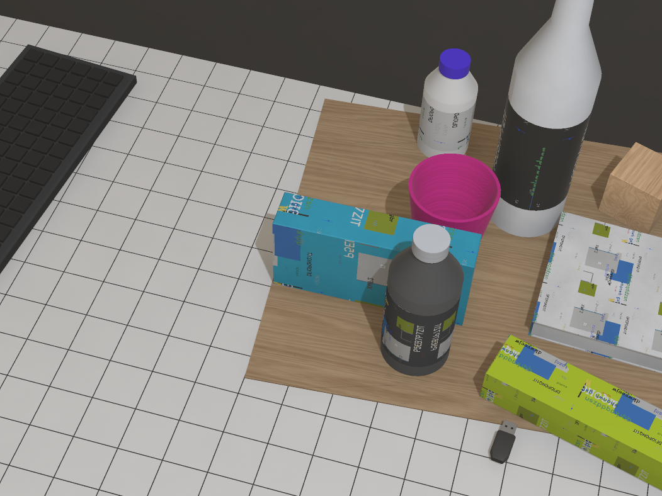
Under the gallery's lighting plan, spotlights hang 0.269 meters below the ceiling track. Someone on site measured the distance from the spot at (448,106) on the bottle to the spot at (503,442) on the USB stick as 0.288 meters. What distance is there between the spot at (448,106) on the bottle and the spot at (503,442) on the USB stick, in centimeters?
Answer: 28.8
